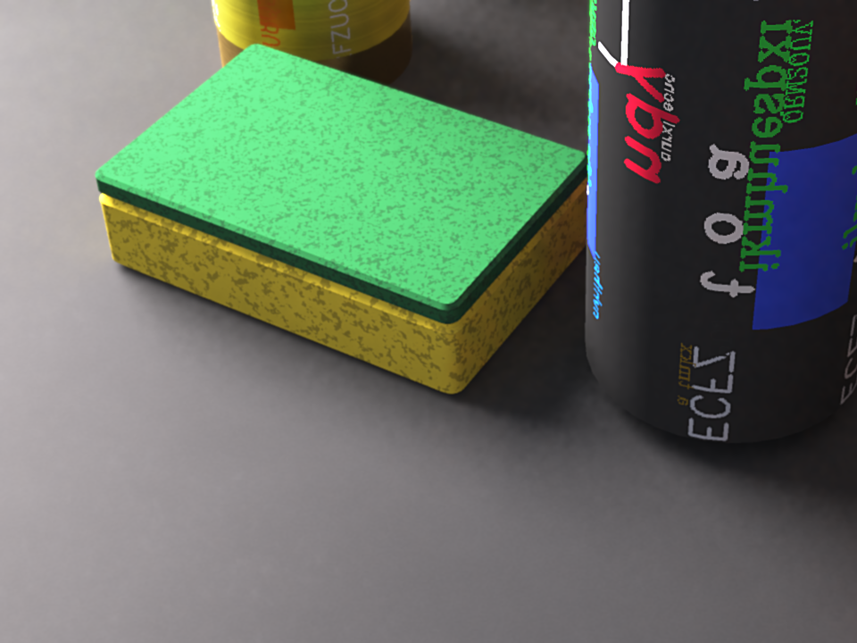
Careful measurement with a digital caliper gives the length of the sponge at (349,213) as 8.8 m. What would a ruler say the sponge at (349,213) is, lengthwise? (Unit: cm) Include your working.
8.8 m can't be right, so I'll go by the picture.
Distance from the camera: about 43.8 cm
Edges: (149, 127), (549, 286)
Size in the image = sqrt((549 - 149)^2 + (286 - 127)^2) = 430 px
Focal length: about 1830 px
Physical size = distance from the camera * size in the image / focal length = 43.8 * 430 / 1830 = 10.3 cm
